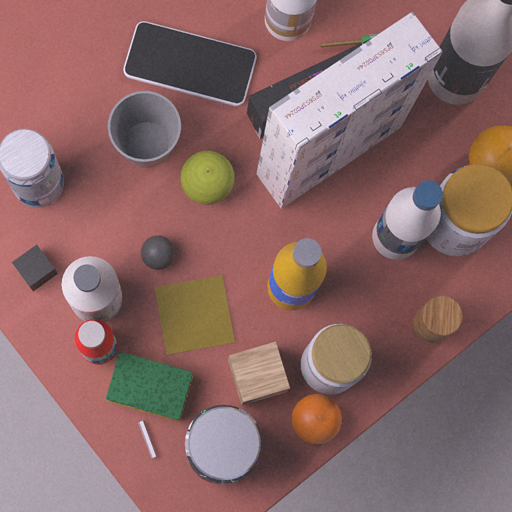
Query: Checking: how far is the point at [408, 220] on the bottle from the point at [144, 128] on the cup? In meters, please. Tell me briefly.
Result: 0.38 m or so.
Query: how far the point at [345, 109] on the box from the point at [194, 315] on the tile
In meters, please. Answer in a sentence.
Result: They're about 0.37 m apart.
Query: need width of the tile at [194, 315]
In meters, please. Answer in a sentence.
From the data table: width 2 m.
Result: It looks closer to 0.08 m, so I'd double-check that 2 m.
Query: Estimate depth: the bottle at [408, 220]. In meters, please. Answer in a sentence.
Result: It's about 1.47 m away.
